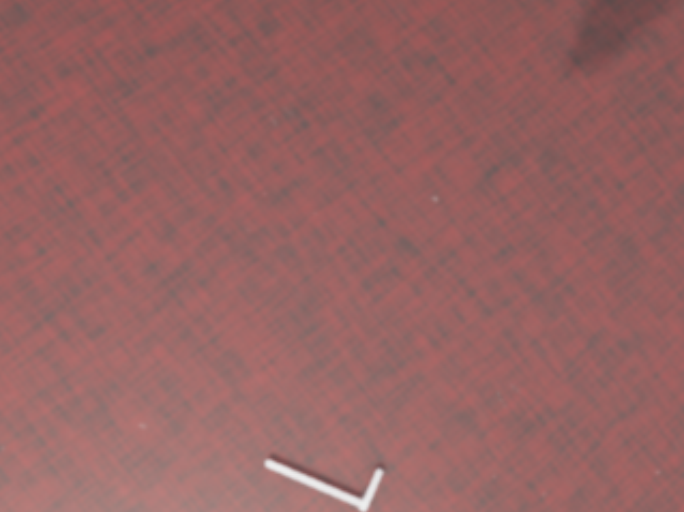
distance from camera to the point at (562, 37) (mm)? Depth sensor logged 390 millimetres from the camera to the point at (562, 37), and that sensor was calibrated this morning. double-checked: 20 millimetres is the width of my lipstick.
390 millimetres
